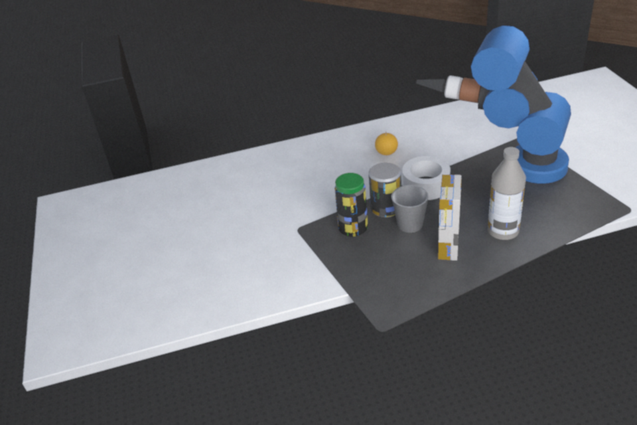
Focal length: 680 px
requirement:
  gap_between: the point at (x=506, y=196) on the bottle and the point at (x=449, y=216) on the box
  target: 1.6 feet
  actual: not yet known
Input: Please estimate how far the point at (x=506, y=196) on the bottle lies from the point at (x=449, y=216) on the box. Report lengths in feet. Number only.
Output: 0.4
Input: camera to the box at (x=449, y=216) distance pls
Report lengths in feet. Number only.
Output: 4.5
